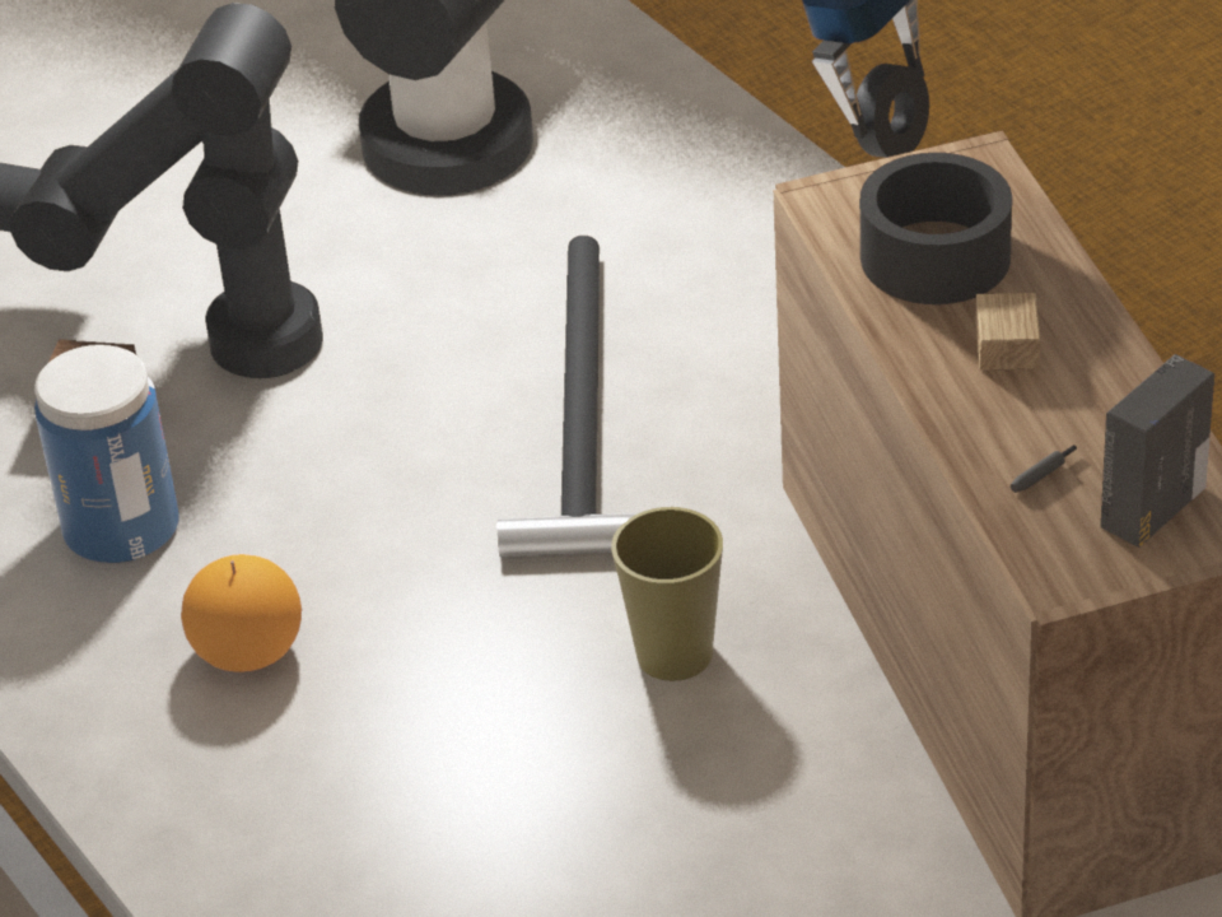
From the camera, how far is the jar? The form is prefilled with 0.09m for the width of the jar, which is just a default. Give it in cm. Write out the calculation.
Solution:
Actual span ~ 8.0 cm
Edge pixels: (48, 466), (165, 440)
Span in pixels = sqrt((165 - 48)**2 + (466 - 440)**2) = 120 px
Focal length ~ 3360 px
Distance = focal length * actual span / span in pixels = 3360 * 8.0 / 120 = 224.0 cm
